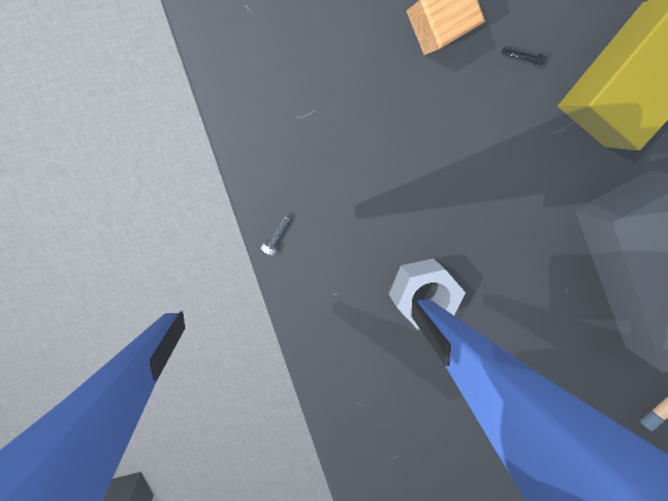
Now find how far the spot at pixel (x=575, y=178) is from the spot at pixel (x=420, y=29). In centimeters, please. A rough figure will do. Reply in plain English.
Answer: 14 cm or so.
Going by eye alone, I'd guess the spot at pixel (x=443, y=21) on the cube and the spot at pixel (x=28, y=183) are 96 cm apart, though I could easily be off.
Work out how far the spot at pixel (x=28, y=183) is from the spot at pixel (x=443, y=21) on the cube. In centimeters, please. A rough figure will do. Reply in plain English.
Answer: That's roughly 105 cm.
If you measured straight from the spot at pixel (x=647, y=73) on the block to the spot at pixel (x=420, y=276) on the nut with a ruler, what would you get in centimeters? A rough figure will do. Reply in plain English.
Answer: ~16 cm
